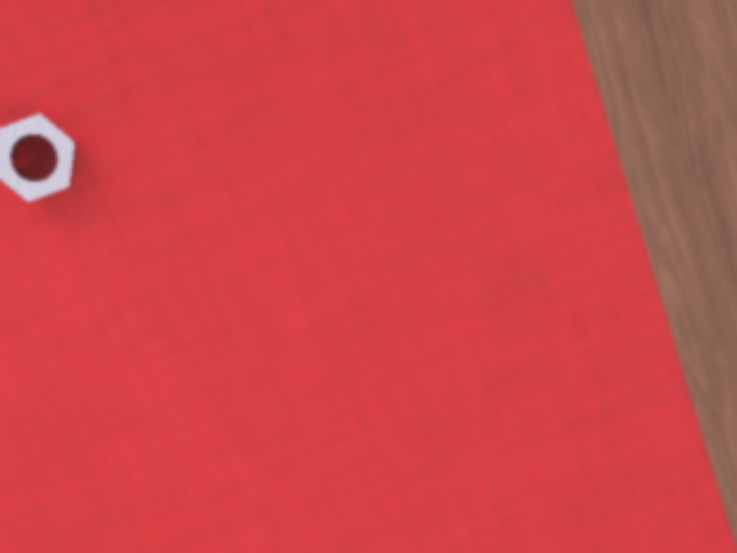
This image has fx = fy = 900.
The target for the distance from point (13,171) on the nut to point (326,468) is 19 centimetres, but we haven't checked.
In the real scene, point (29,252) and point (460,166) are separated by 12 centimetres, point to point.
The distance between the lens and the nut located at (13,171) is 22 centimetres.
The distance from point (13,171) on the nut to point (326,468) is 12 centimetres.
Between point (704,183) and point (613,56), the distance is 18 centimetres.
